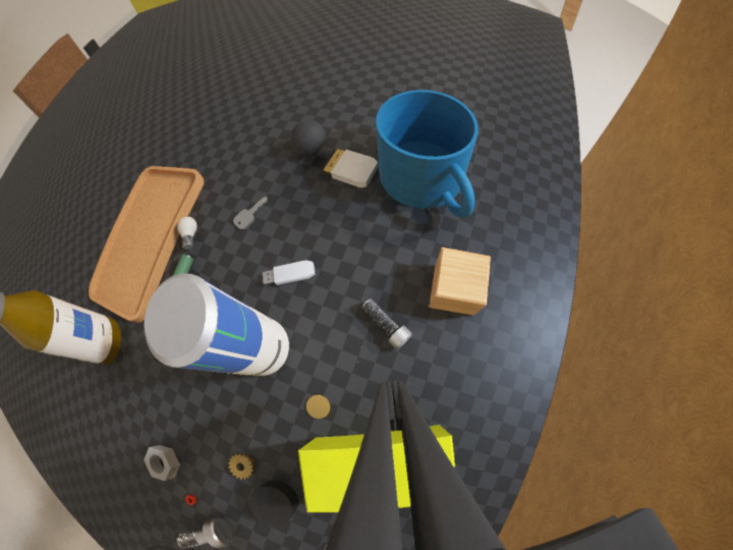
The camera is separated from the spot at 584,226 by 73.3 centimetres.
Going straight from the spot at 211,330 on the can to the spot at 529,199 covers 31.9 centimetres.
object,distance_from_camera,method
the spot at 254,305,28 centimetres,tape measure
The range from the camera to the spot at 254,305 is 28 centimetres.
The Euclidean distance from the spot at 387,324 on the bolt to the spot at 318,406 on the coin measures 9 centimetres.
